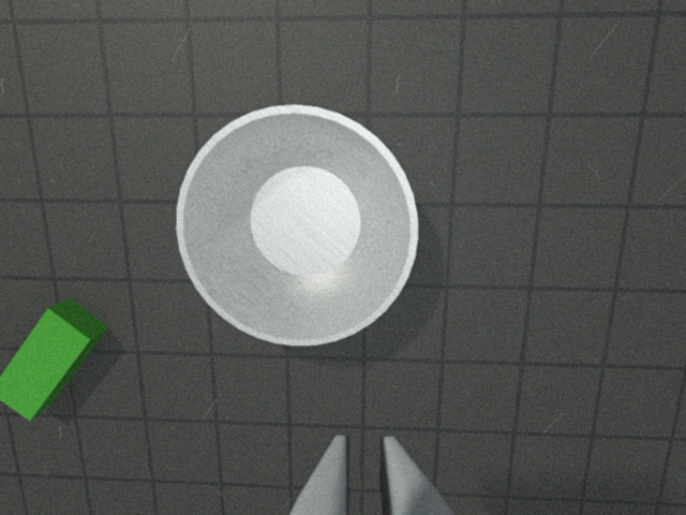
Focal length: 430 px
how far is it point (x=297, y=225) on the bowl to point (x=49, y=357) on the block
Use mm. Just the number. 154
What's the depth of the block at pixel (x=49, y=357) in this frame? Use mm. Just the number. 235
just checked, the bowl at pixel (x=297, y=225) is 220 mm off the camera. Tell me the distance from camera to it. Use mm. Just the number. 220
